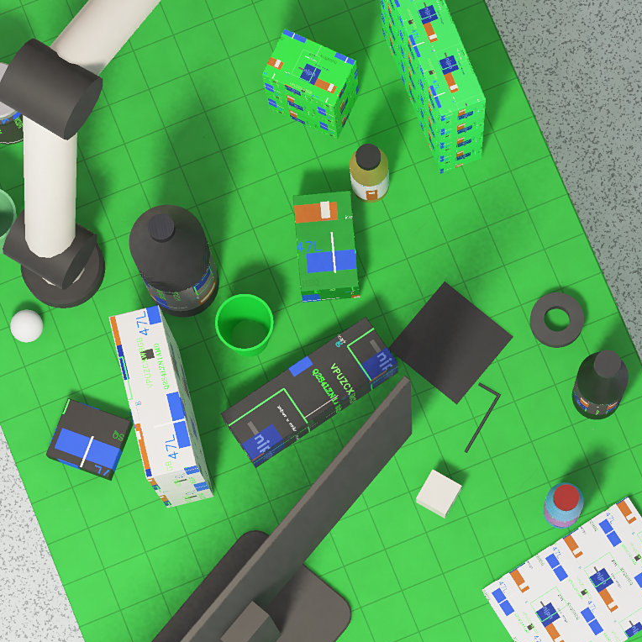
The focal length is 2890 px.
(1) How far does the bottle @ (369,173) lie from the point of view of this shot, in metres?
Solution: 3.46
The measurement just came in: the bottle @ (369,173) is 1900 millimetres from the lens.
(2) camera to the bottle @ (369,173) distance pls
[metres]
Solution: 1.9
